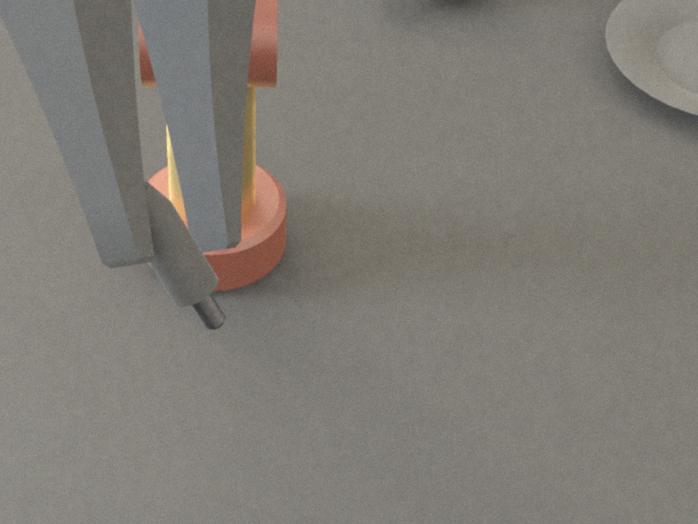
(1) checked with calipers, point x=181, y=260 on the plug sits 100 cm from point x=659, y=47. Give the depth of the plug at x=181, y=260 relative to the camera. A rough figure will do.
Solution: Roughly 54 cm
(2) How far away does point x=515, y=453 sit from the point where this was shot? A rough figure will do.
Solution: Roughly 114 cm
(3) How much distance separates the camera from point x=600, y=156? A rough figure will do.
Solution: Roughly 137 cm
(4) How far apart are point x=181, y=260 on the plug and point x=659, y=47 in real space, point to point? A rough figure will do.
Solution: 100 cm
